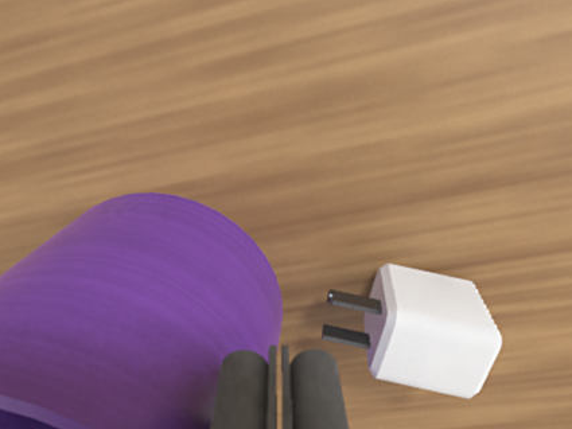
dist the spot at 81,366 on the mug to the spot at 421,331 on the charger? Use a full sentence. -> The segment joining the spot at 81,366 on the mug and the spot at 421,331 on the charger has a length of 8.7 centimetres.
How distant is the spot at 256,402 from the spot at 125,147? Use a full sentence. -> A string stretched from the spot at 125,147 to the spot at 256,402 would measure 10.6 centimetres.
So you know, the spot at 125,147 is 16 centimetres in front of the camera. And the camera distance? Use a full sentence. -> The spot at 125,147 has a depth from the camera of 16 centimetres.
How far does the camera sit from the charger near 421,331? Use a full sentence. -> The camera sees the charger near 421,331 at a depth of 13.3 centimetres.
